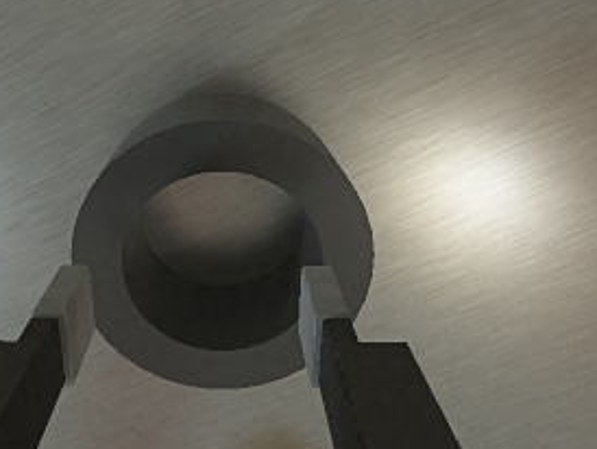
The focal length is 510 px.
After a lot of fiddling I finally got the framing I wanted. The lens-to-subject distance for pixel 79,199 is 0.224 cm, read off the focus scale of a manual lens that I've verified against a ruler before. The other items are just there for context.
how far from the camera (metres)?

0.224 cm can't be right. It looks like about 0.224 m.

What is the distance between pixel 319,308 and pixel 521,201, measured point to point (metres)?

About 0.151 m.

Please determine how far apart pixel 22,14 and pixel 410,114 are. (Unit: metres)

About 0.17 m.

